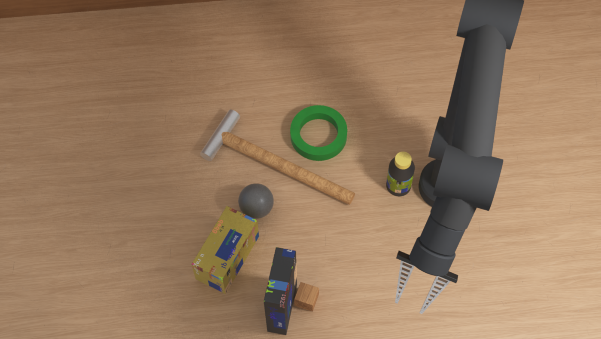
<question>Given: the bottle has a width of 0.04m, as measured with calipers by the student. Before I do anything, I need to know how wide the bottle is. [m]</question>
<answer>0.04m</answer>
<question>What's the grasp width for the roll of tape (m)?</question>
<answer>~0.09m</answer>
